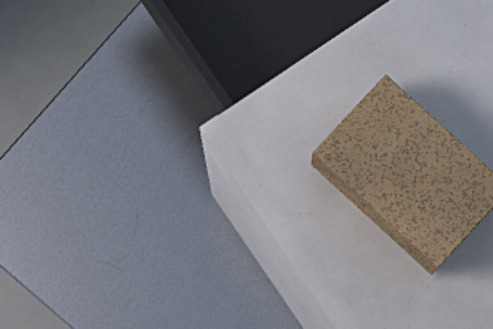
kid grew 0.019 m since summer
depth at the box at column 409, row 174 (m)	1.4
